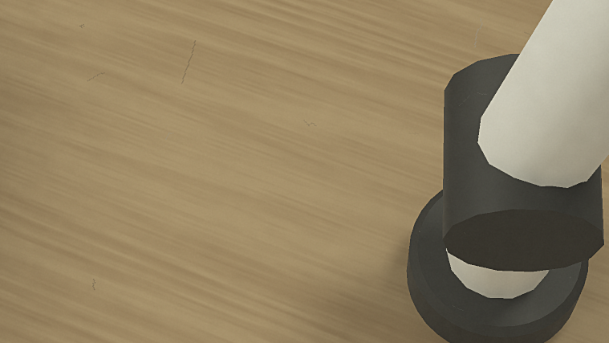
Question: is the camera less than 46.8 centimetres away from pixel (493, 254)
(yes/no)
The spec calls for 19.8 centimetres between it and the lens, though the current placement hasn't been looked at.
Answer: no

